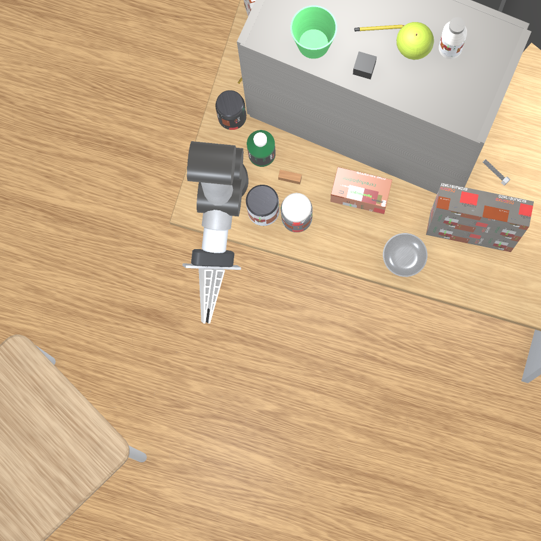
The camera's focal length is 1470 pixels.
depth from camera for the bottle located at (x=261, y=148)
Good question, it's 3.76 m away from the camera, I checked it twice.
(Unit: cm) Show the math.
Depth ≈ 376.0 cm (from the question)
No estimate is needed, so the answer is 376.0 cm.
